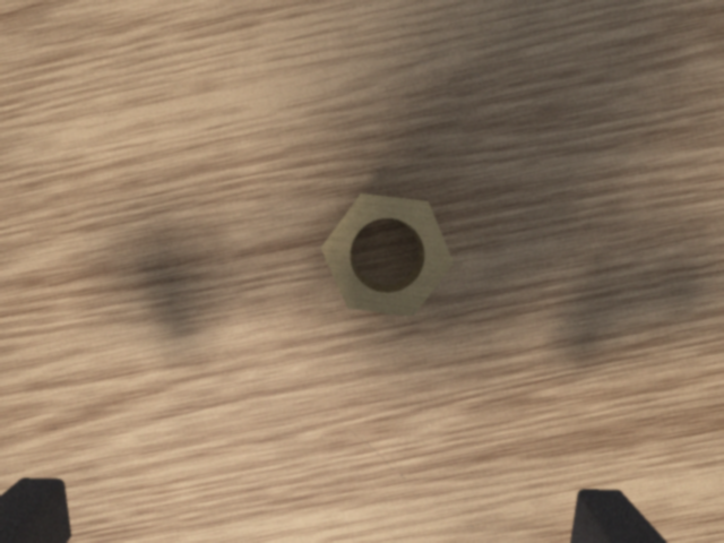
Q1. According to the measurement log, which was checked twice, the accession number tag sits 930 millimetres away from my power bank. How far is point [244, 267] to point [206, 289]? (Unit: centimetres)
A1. around 1.4 cm

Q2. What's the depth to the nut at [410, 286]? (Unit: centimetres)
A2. around 13.2 cm

